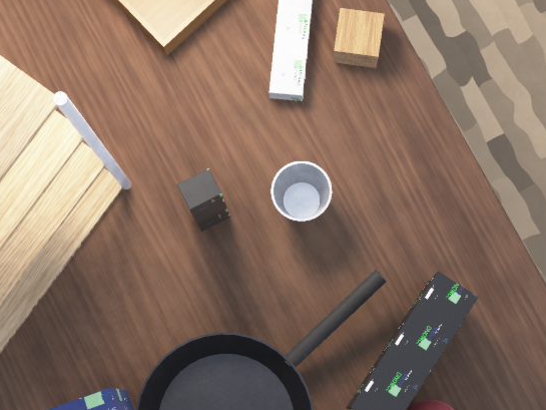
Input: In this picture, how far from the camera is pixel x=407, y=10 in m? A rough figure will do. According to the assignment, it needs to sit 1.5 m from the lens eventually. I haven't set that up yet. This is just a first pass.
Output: Depth: 2.7 m.
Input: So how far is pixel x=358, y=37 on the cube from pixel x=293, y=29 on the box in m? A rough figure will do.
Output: About 0.1 m, straight-line.
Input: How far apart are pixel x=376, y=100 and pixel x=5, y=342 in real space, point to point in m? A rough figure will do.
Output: It comes to 0.6 m.
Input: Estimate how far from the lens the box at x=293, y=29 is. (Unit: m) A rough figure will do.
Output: Its depth is about 1.9 m.
